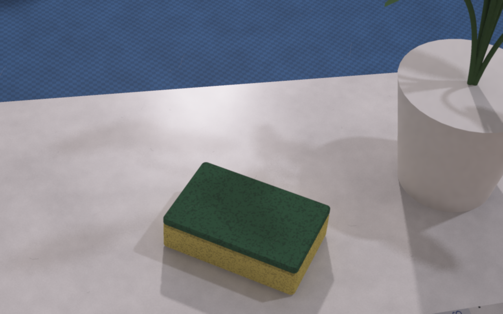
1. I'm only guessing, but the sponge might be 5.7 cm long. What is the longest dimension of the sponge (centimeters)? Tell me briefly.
close to 11 cm
